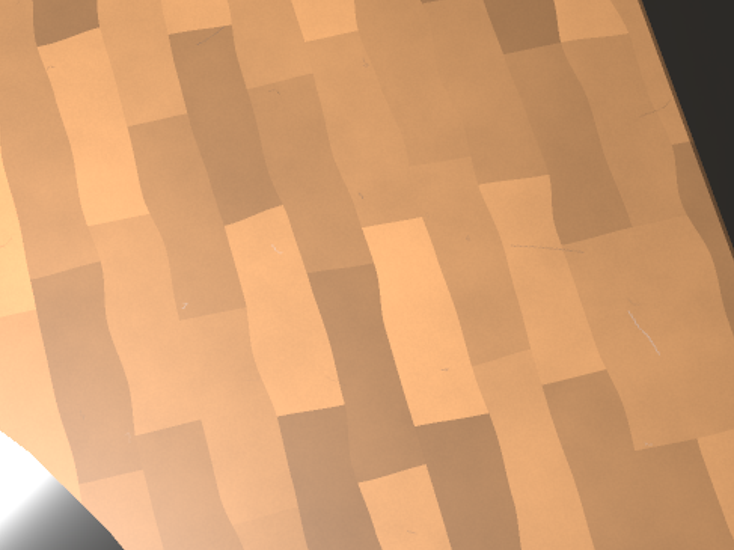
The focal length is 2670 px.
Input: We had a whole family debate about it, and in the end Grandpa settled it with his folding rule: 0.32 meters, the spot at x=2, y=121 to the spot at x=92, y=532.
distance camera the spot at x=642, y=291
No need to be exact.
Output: It's 0.75 meters away.
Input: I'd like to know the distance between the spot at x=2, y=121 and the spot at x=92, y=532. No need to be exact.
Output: 0.32 meters
